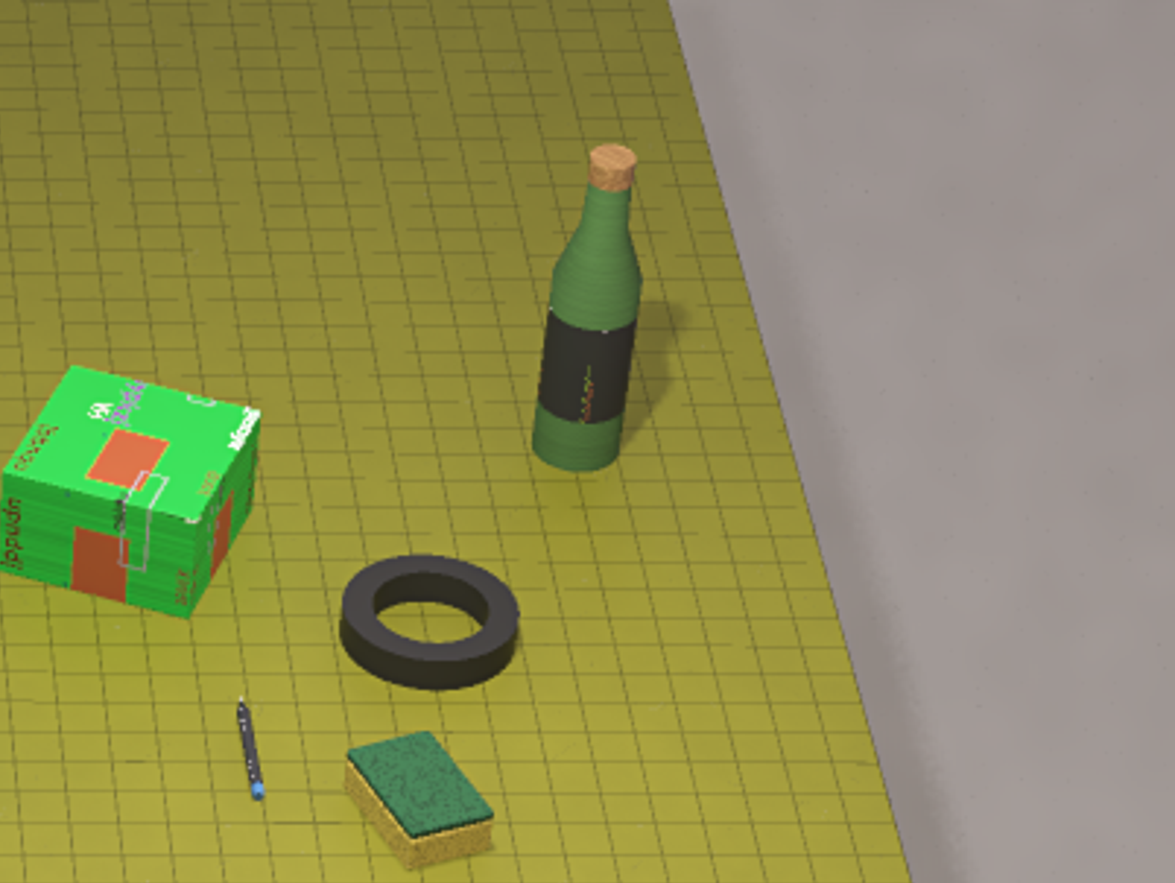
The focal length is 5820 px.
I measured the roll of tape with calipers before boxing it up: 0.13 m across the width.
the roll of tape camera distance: 4.18 m
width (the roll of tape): 0.13 m
